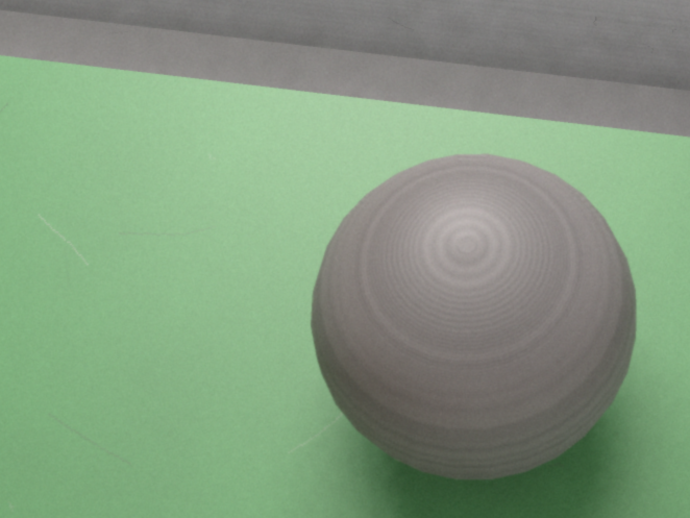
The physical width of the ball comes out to 0.042 m.
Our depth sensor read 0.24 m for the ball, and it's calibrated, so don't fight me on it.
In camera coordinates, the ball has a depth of 0.24 m.
